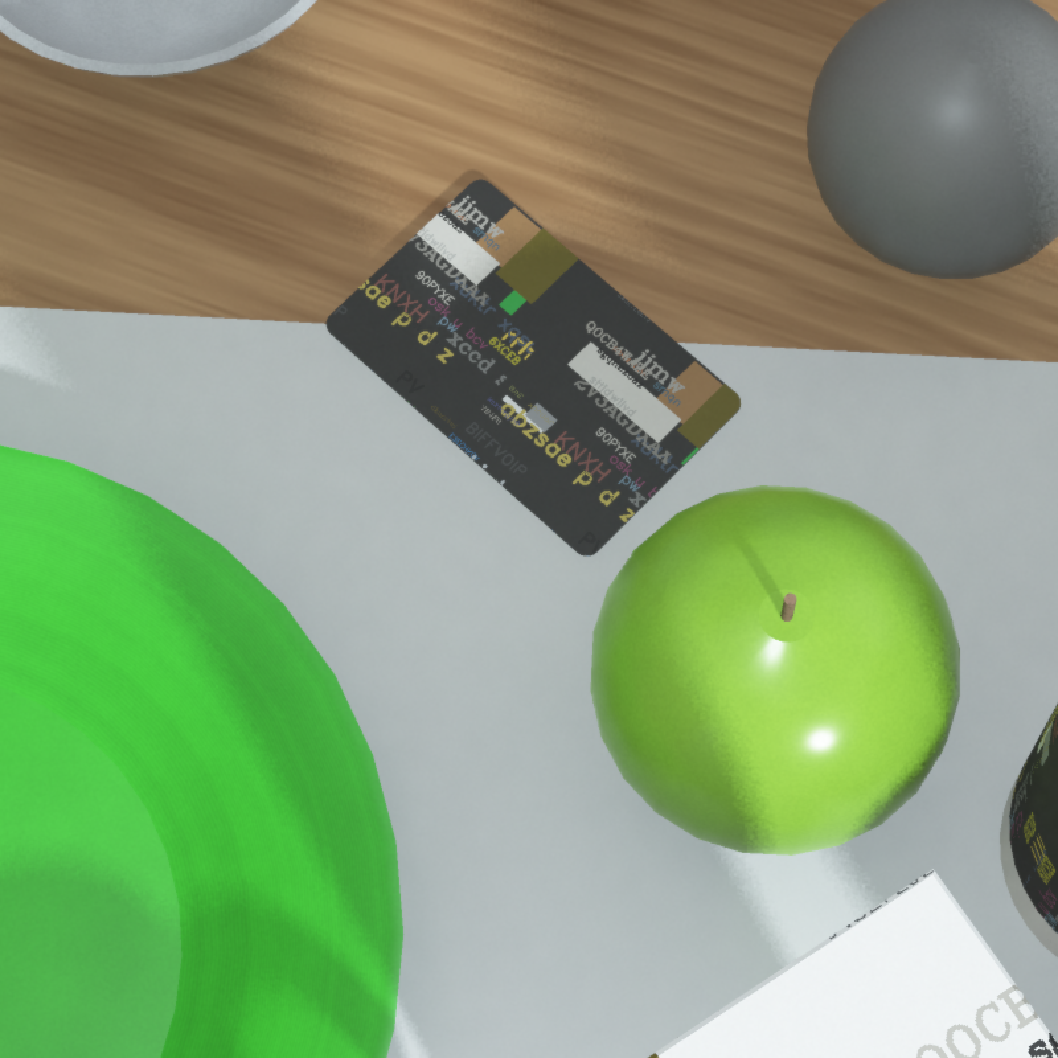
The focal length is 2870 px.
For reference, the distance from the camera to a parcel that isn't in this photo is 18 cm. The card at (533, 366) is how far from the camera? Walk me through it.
True span ~ 5.4 cm
Edge pixels: (458, 447), (605, 282)
Span in pixels = sqrt((605 - 458)**2 + (447 - 282)**2) = 221 px
Depth = focal length * true span / span in pixels = 2870 * 5.4 / 221 = 70.1 cm
